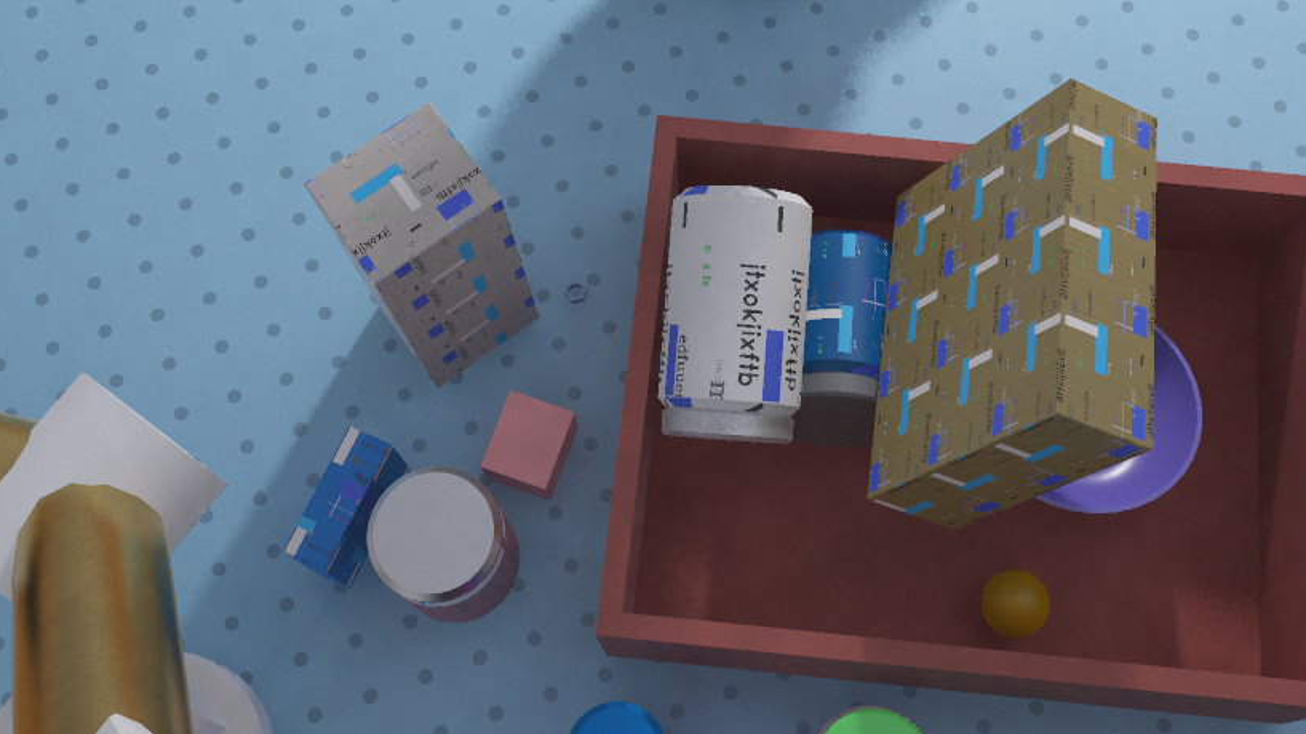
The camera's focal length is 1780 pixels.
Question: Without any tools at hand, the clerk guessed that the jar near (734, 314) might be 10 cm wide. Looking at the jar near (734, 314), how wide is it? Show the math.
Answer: Depth ~ 97.4 cm
Edge pixels: (666, 308), (804, 318)
Size in the image = sqrt((804 - 666)**2 + (318 - 308)**2) = 138 px
Actual size = depth * size in the image / focal length = 97.4 * 138 / 1780 = 7.6 cm
